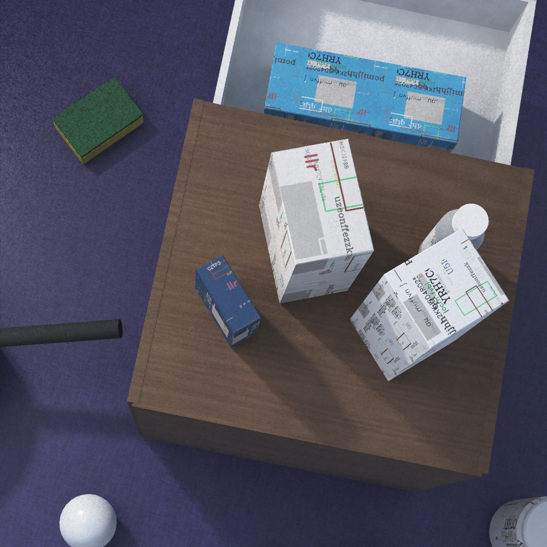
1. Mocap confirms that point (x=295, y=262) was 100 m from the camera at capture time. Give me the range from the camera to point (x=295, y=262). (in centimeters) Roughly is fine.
I think there's been a mix-up: it looks like 104 cm, not 100 m.
